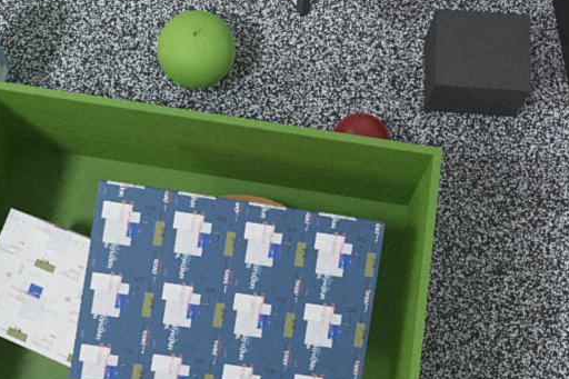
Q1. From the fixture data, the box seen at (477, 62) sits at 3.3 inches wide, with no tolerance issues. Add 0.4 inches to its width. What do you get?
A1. Going by the figure you gave, it's 3.7 inches.

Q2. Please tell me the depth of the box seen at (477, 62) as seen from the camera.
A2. The distance between the lens and the box seen at (477, 62) is 35.3 inches.

